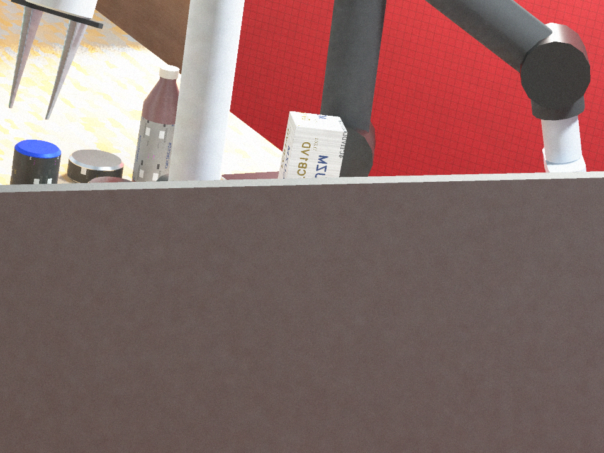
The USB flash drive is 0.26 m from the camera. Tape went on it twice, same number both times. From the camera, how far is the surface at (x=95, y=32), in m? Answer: 3.75
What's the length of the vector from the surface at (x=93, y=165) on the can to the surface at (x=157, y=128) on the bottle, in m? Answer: 0.12
